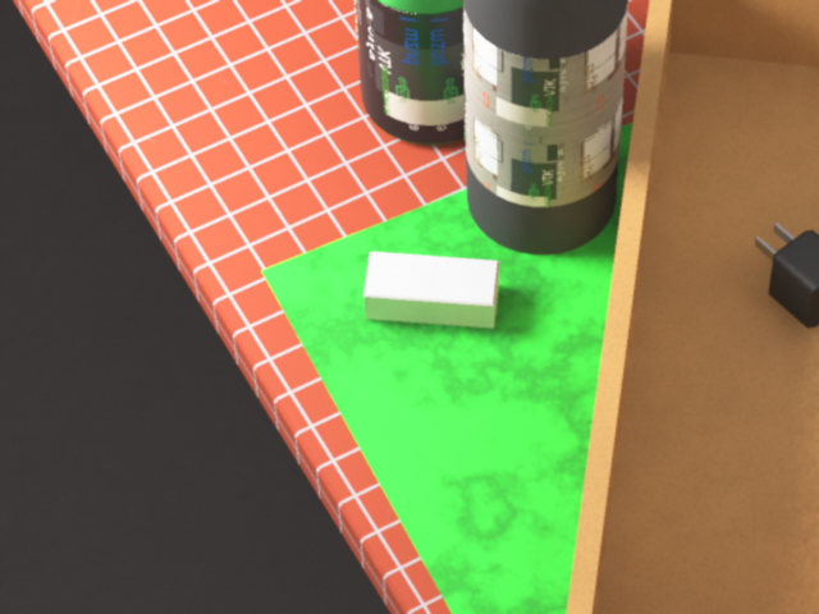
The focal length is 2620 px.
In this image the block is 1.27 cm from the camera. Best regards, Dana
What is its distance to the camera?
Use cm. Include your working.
1.27 cm can't be right, so I'll go by the picture.
Physical size: about 6.4 cm
Edge pixels: (366, 285), (497, 294)
Size in pixels = sqrt((497 - 366)^2 + (294 - 285)^2) = 131 px
Distance = focal length * physical size / size in pixels = 2620 * 6.4 / 131 = 128.0 cm
